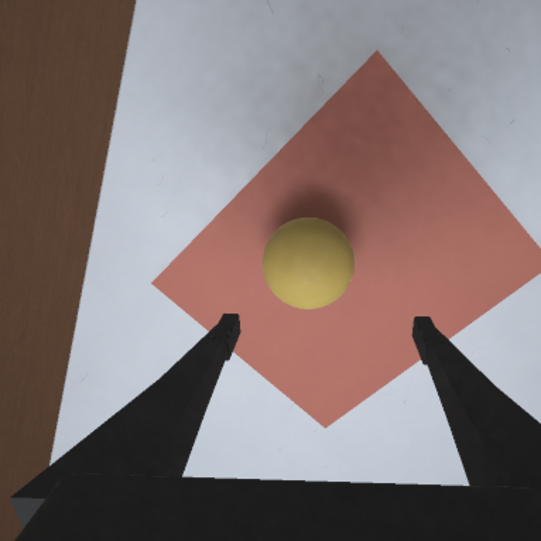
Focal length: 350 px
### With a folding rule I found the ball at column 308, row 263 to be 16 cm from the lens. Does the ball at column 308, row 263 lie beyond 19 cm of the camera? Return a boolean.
False

